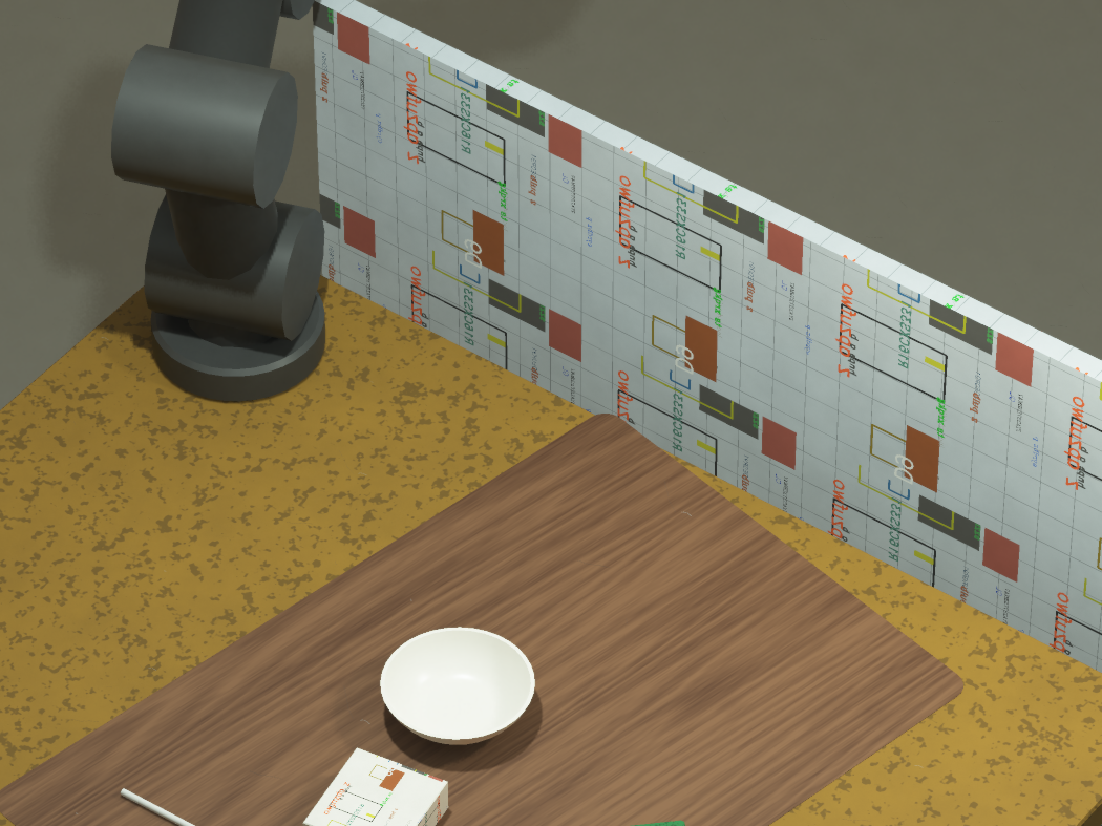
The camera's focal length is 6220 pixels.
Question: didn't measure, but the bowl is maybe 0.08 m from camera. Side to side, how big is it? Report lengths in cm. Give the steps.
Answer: Distance from the camera ≈ 466.3 cm
Opposite edges: (381, 686), (533, 686)
Size in the image = 533 - 381 = 152 px
Actual size = distance from the camera × size in the image / focal length = 466.3 × 152 / 6220 = 11.4 cm
